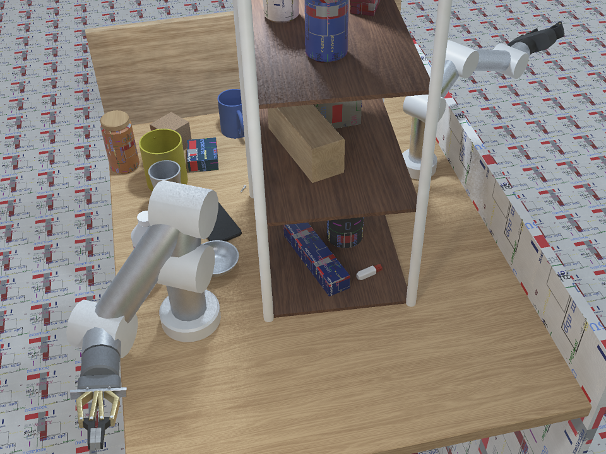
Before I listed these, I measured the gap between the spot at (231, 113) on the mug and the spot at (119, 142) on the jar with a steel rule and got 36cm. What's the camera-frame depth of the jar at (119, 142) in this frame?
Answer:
224.3cm
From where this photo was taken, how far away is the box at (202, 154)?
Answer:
232.3cm
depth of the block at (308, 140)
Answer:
173.8cm
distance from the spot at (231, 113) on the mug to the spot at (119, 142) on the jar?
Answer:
36cm
